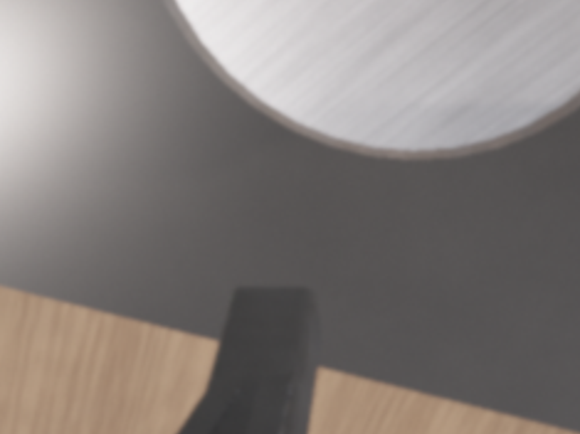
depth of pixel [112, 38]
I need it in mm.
174mm
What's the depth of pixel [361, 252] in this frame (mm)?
193mm
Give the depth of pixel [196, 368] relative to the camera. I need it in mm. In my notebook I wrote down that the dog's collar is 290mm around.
223mm
